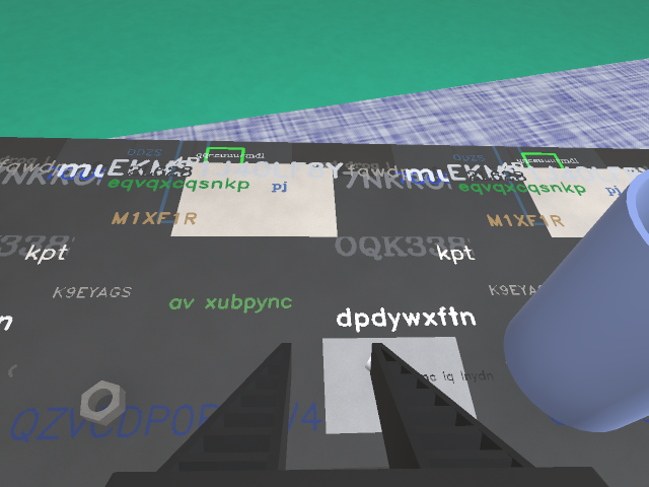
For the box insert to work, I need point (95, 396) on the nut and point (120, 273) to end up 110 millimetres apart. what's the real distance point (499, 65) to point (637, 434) About 2204 millimetres
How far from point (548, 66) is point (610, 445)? About 2331 millimetres
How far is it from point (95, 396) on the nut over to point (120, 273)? About 73 millimetres
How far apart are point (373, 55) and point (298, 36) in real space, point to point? About 419 millimetres
